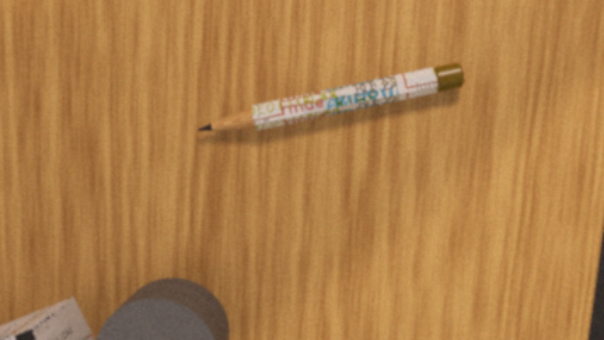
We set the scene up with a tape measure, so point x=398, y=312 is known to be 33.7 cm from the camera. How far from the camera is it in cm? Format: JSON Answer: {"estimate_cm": 33.7}
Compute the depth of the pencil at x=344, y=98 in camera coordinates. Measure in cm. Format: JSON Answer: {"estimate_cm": 31.1}
